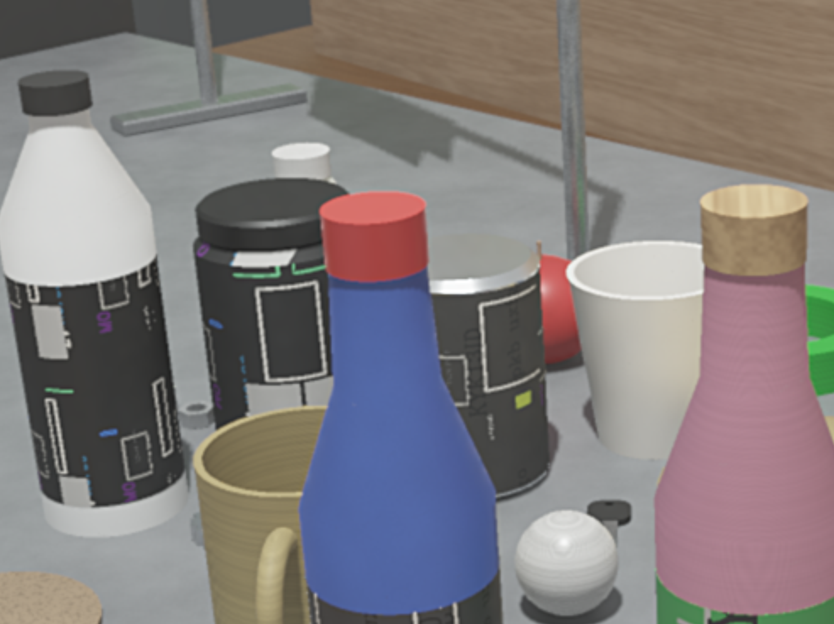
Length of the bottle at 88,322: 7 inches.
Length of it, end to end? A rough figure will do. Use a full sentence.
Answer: Along its longest axis, the bottle at 88,322 measures 7 inches.
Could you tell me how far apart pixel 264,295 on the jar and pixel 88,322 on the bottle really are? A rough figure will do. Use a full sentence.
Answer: Measured point to point, pixel 264,295 on the jar and pixel 88,322 on the bottle are 3 inches apart.
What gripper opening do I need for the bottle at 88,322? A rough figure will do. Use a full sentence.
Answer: The true width of the bottle at 88,322 is 2 inches.
